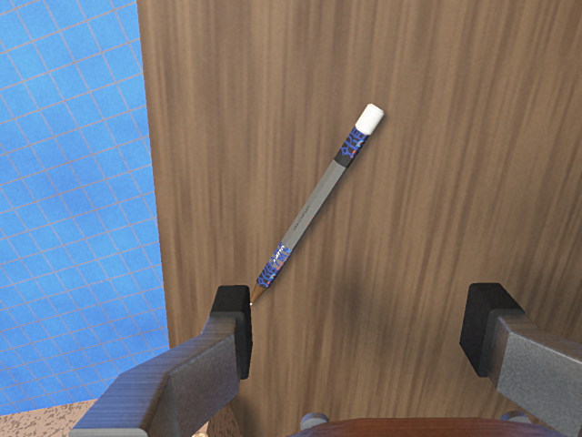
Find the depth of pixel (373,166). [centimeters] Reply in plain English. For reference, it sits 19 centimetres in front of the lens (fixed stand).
19 centimetres, as you mentioned.
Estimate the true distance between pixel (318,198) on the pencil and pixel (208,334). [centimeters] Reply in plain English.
9.5 centimetres
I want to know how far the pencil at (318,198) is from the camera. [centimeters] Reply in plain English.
18.9 centimetres from the camera.
